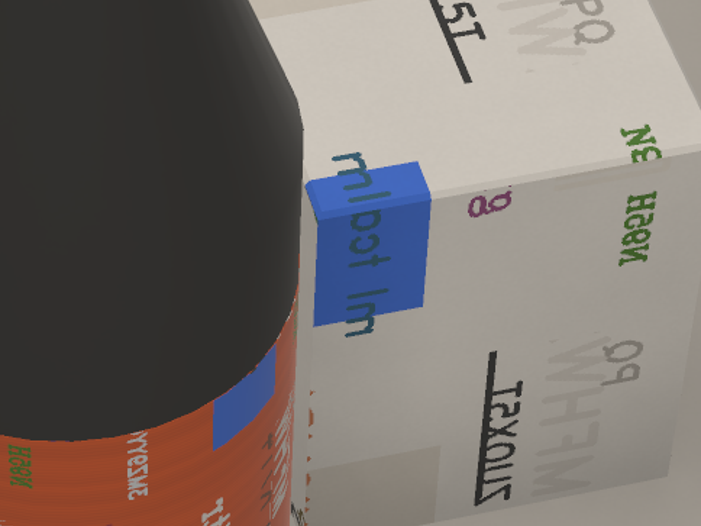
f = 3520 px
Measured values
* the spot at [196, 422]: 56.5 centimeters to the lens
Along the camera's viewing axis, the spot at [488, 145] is 66.9 centimeters out.
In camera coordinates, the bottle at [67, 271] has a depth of 53.2 centimeters.
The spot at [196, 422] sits 56.5 centimeters from the camera.
